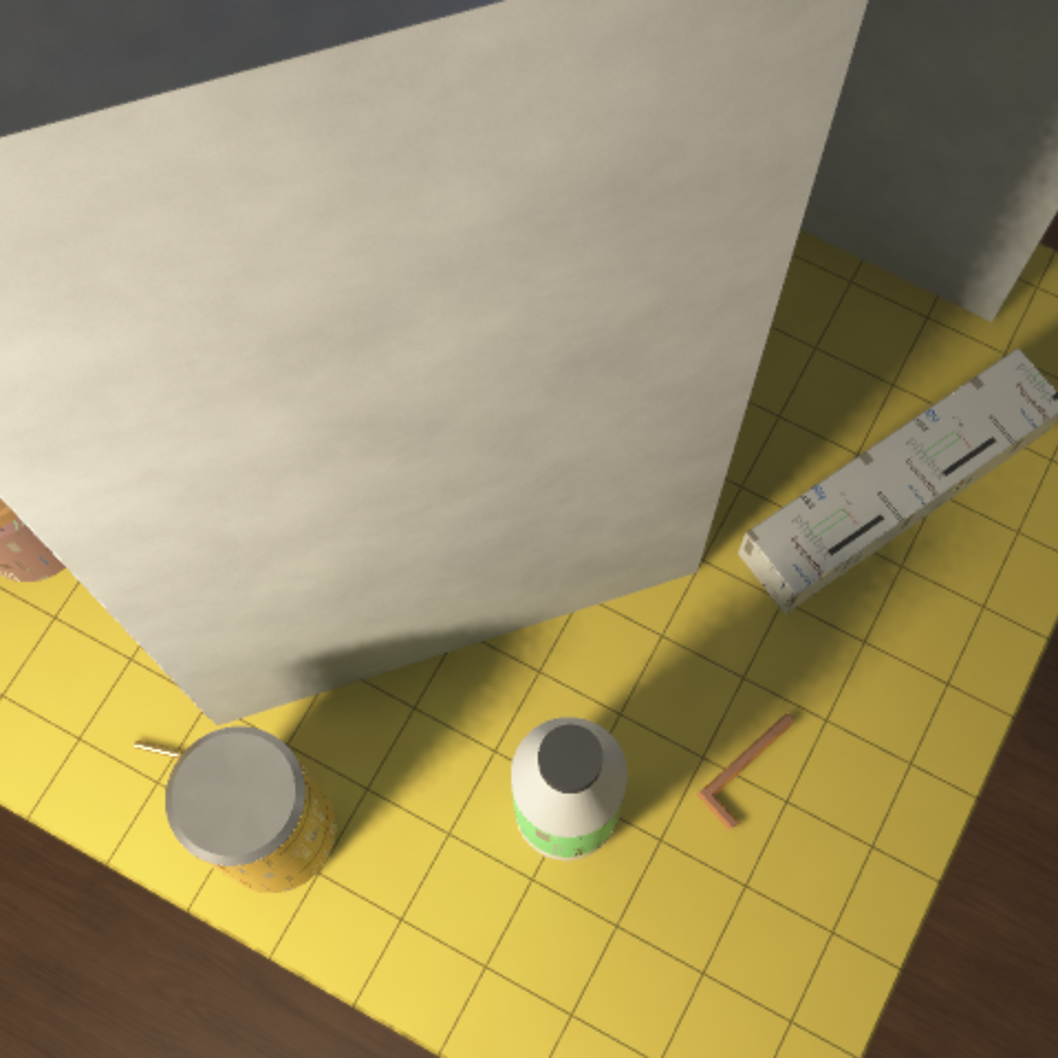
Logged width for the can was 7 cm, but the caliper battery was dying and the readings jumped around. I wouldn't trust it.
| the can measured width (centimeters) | 6 |
